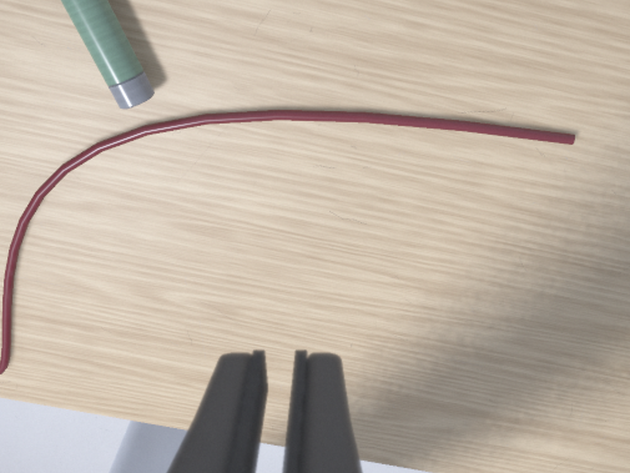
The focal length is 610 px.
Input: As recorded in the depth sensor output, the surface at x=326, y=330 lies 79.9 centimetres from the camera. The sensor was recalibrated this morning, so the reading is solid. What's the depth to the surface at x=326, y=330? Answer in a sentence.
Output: Along the camera's viewing axis, the surface at x=326, y=330 is 79.9 centimetres out.
